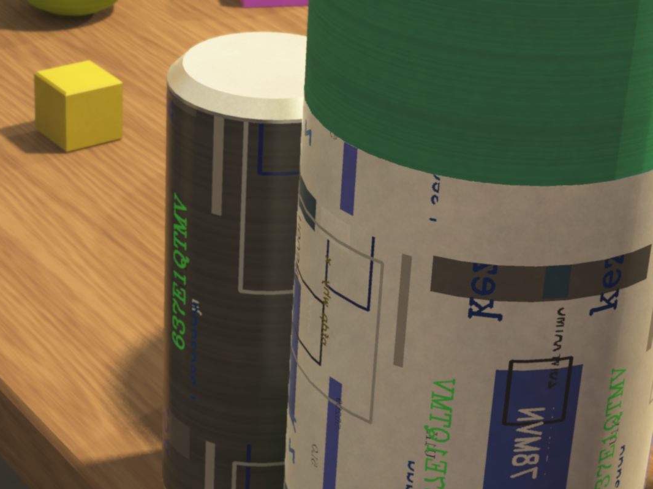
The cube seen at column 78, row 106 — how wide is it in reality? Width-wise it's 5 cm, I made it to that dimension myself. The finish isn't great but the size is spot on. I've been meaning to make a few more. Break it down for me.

Actual size = 5.0 cm (from the question)
There's nothing to calculate: the width is 5.0 cm.
